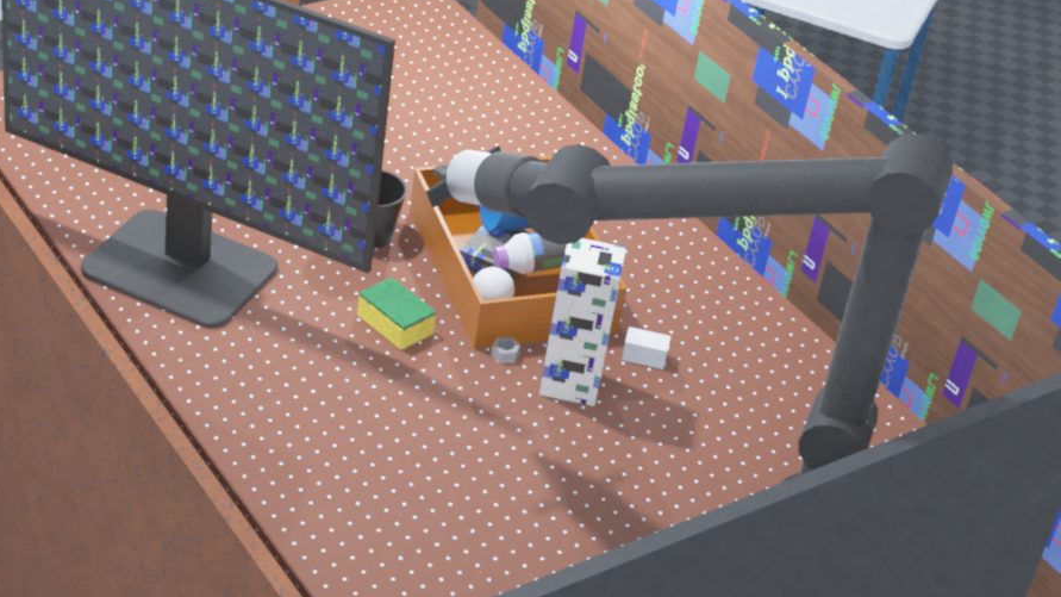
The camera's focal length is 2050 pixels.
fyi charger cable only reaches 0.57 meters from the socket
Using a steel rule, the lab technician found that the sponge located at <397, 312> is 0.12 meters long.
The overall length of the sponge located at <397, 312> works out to 0.12 meters.
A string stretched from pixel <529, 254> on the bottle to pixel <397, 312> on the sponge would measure 0.25 meters.
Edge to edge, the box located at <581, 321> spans 0.08 meters.
